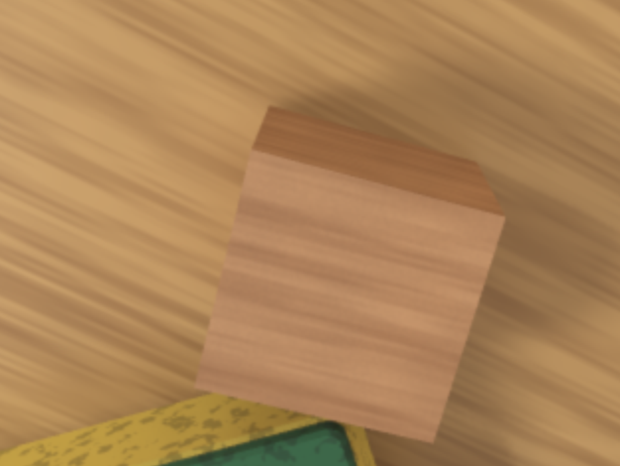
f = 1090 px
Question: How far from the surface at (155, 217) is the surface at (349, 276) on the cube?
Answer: I'd say 6cm.

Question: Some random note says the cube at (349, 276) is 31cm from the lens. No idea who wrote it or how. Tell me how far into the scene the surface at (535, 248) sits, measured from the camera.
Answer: Roughly 24cm from the viewpoint.

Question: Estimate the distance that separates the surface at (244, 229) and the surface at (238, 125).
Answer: My estimate is 5cm.

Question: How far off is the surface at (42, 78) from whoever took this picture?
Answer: Approximately 23cm.

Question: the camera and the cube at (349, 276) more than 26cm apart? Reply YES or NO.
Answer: NO

